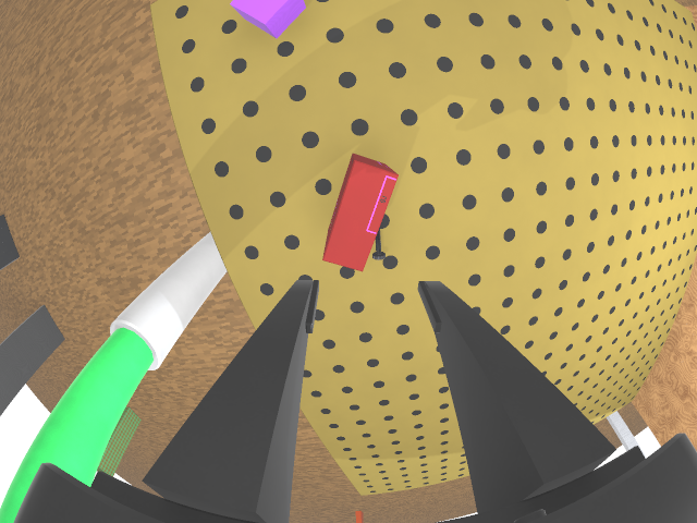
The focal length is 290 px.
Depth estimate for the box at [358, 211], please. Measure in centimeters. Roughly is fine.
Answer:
Roughly 18 centimeters from the viewpoint.
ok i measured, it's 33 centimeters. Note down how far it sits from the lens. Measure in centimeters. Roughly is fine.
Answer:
That's 33 centimeters.
